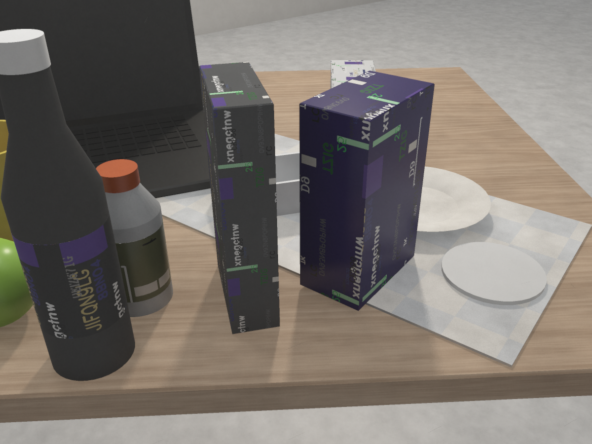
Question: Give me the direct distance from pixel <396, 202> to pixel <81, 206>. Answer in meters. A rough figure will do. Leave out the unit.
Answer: 0.24

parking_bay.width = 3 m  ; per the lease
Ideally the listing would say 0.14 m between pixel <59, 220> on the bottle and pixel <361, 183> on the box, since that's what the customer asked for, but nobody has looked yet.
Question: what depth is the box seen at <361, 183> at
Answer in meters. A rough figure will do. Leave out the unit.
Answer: 0.41

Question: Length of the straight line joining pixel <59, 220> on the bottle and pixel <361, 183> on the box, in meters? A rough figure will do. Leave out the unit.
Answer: 0.2

